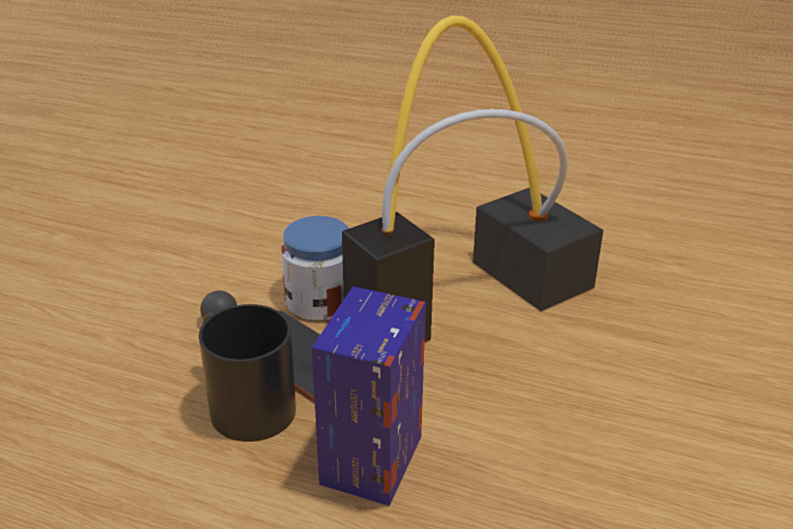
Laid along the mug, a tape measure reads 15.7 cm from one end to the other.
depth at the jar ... 115.4 cm
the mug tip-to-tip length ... 15.7 cm
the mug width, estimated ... 9.9 cm
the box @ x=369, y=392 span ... 21.9 cm
